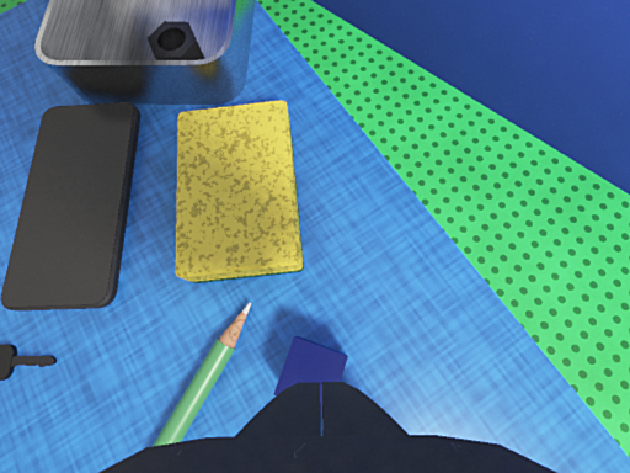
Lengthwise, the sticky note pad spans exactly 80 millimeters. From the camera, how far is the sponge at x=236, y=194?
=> 203 millimeters
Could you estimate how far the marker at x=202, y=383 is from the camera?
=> 186 millimeters
